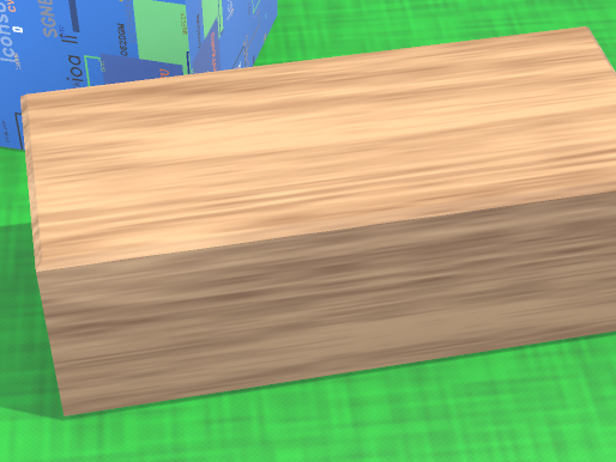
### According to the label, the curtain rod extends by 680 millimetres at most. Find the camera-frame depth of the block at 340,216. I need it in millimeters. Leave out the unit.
264

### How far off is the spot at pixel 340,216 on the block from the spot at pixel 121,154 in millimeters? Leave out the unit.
46

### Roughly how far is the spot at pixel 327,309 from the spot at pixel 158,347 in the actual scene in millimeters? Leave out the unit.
33

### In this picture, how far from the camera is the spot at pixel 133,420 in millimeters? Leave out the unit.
283

